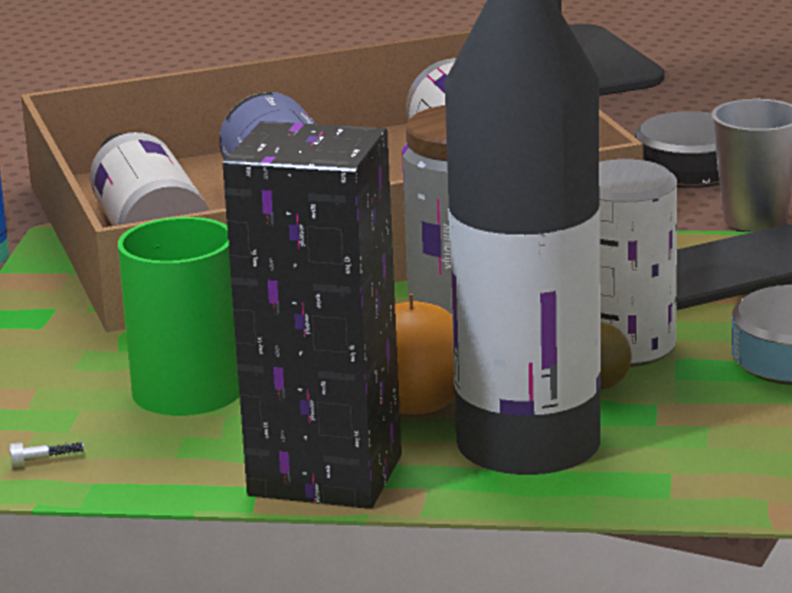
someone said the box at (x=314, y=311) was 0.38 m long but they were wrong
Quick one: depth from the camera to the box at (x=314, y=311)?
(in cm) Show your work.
True span ≈ 22.2 cm
Edges: (304, 124), (320, 503)
Apparent span = √((320 - 304)² + (503 - 124)²) = 379 px
Focal length ≈ 2260 px
Distance = focal length × true span / apparent span = 2260 × 22.2 / 379 = 132.4 cm
